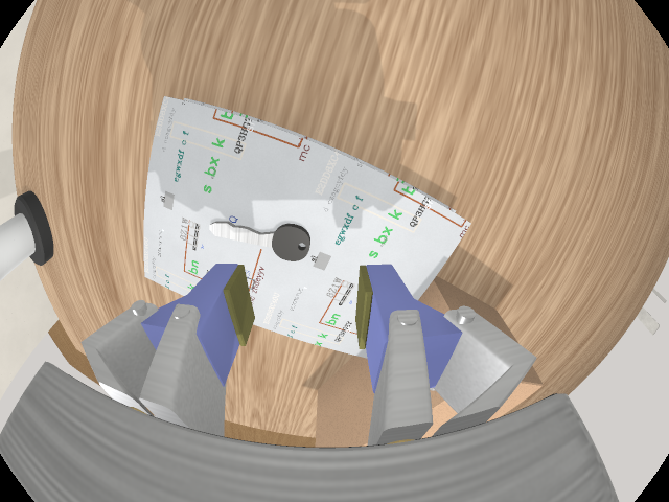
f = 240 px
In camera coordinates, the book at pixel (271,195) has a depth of 108 millimetres.
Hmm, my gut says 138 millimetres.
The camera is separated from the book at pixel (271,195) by 108 millimetres.
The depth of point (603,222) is 131 millimetres.
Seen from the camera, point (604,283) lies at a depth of 170 millimetres.
